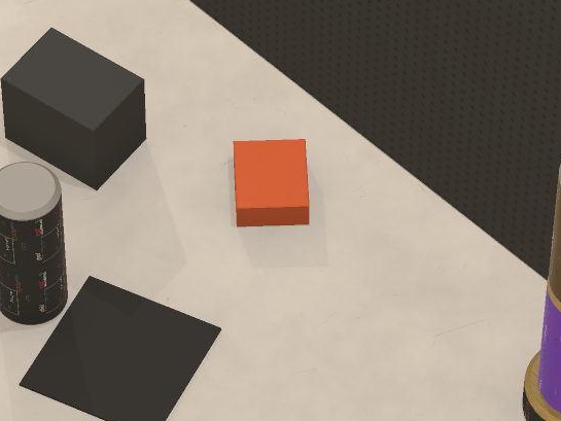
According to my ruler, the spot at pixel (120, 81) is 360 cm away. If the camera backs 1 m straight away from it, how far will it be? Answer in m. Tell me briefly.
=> It works out to 4.6 m.
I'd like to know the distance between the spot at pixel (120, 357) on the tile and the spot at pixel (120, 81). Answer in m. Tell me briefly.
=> Straight line: 0.27 m.
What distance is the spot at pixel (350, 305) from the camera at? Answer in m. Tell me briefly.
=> 3.55 m.
